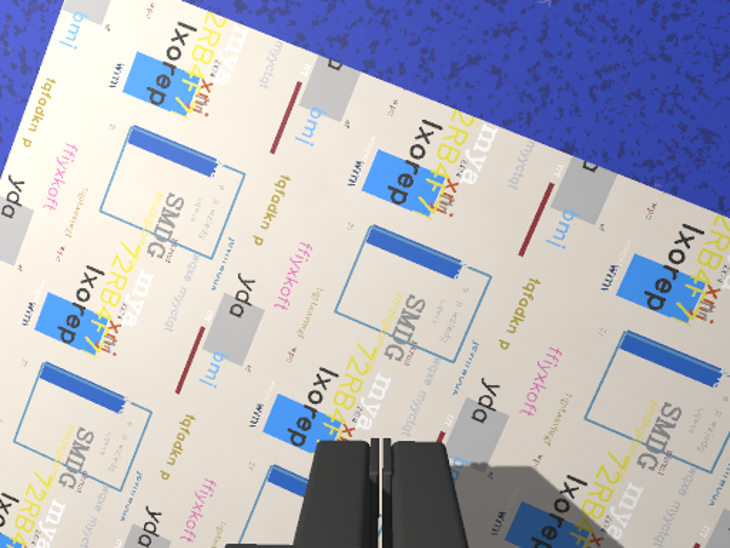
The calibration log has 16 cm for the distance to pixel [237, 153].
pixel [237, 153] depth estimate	16 cm
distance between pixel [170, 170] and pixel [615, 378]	15 cm
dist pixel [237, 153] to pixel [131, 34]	5 cm
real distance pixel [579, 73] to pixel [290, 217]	9 cm
